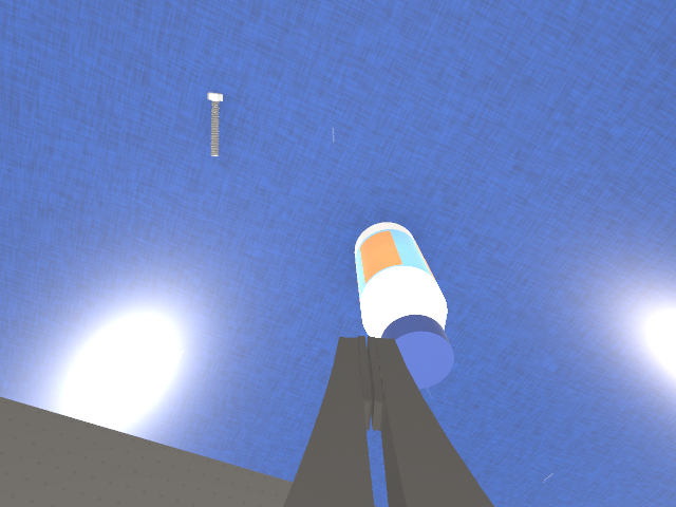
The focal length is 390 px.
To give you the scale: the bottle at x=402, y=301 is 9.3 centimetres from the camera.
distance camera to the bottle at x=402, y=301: 9.3 centimetres
